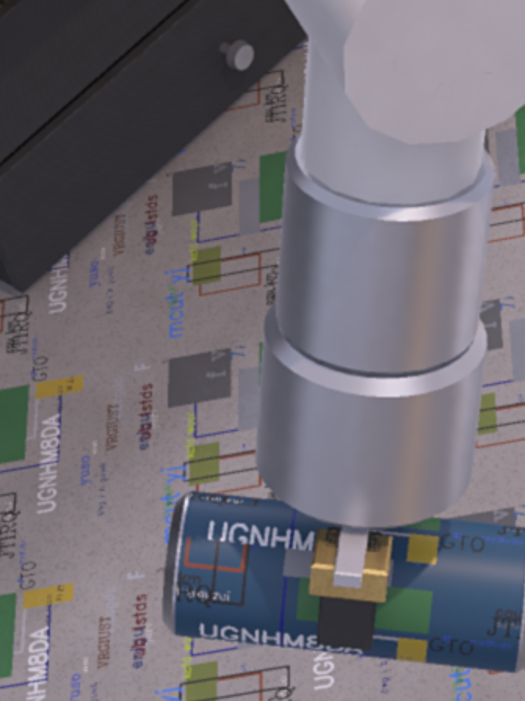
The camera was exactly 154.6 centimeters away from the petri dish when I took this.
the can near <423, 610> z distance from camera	119.4 centimeters
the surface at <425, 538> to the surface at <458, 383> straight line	8.4 centimeters
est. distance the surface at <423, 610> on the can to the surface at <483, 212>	16.1 centimeters
